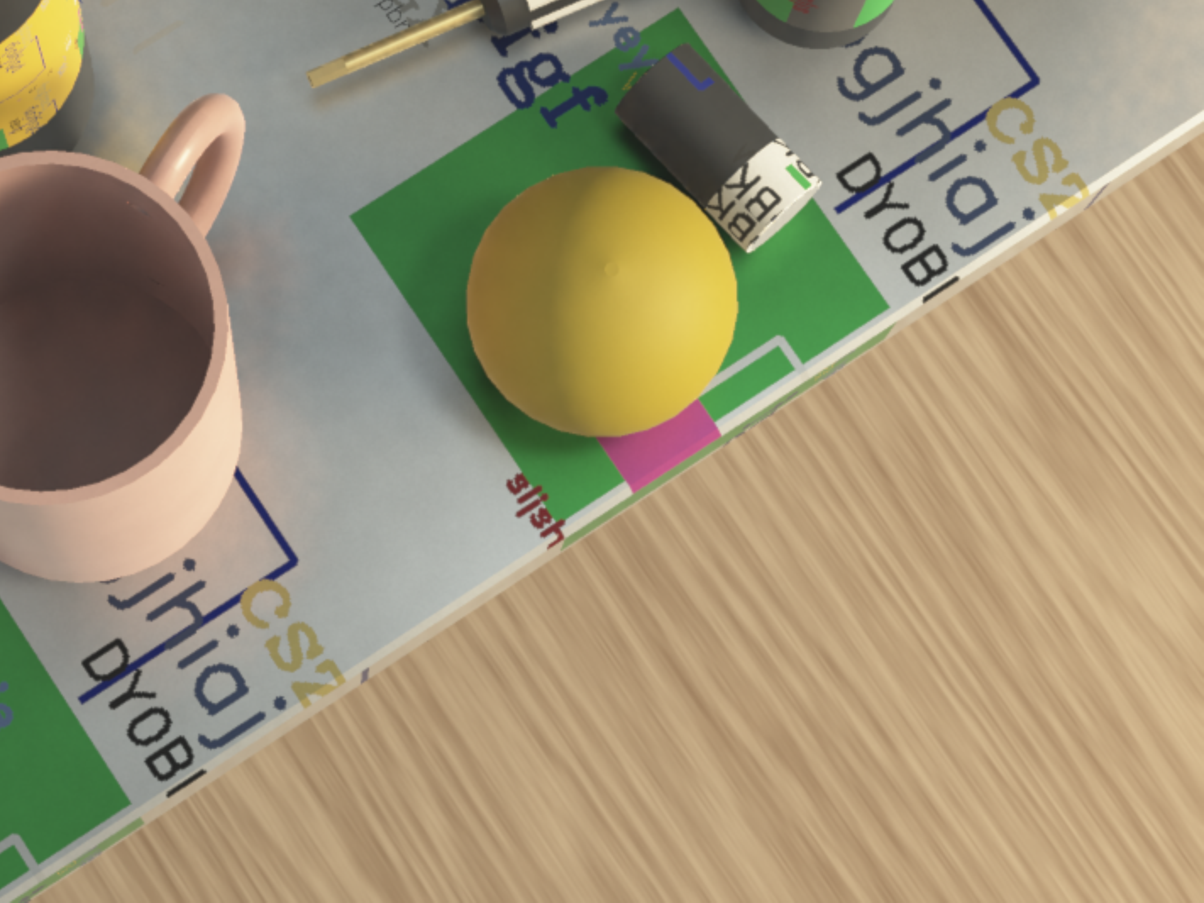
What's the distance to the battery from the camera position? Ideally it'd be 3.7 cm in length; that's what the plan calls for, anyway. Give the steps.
Physical span ≈ 5.2 cm
Edge pixels: (645, 72), (788, 221)
Apparent span = √((788 − 645)² + (221 − 72)²) = 207 px
Focal length ≈ 3440 px
Distance from the camera = focal length × physical span ÷ apparent span = 3440 × 5.2 ÷ 207 = 86.4 cm
